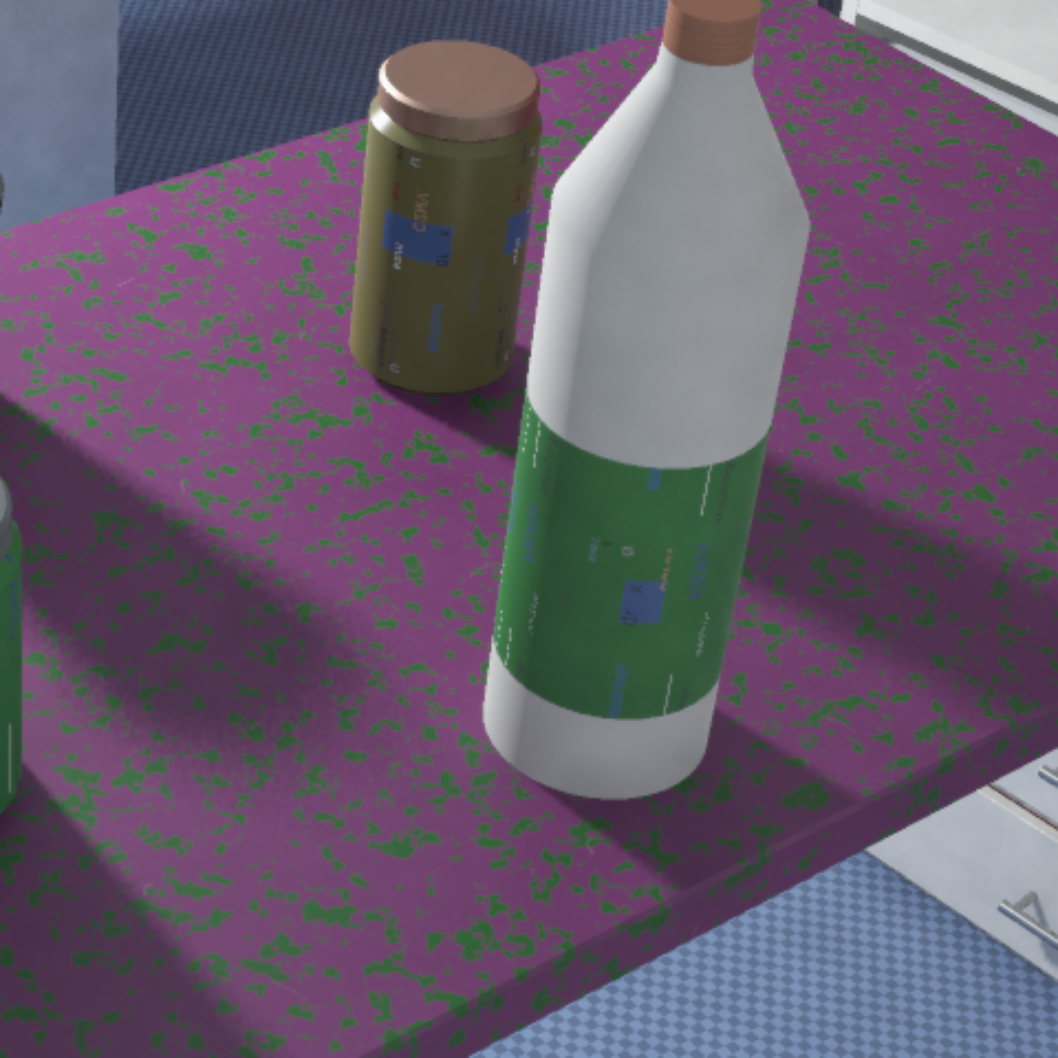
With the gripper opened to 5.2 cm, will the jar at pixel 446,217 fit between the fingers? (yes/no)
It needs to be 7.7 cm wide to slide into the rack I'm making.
No.
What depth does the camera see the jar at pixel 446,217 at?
119.7 cm.
